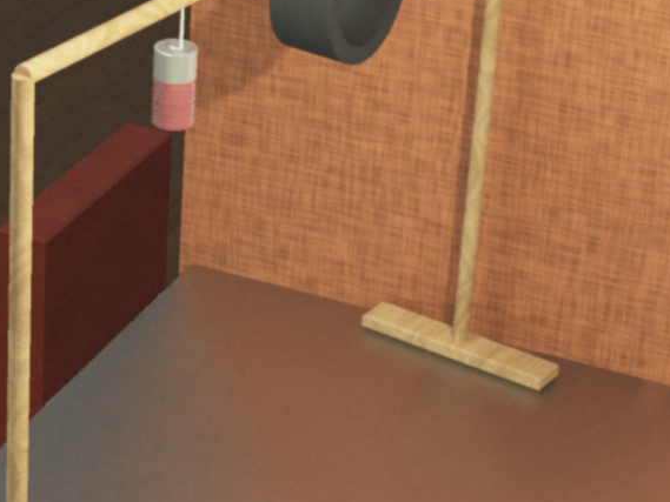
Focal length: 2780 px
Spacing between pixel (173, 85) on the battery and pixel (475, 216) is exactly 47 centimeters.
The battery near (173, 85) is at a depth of 167 centimeters.
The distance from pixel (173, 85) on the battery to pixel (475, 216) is 47 centimeters.
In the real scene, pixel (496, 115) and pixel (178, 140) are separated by 248 centimeters, point to point.
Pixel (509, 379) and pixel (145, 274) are 136 centimeters apart.
